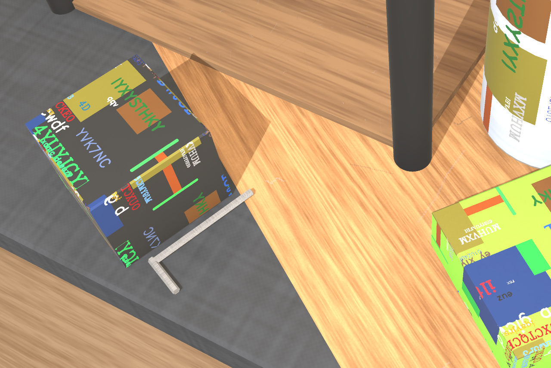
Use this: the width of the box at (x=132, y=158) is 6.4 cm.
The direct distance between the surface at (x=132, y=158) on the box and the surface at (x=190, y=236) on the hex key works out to 5.2 cm.
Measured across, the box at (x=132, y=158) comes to 6.4 cm.
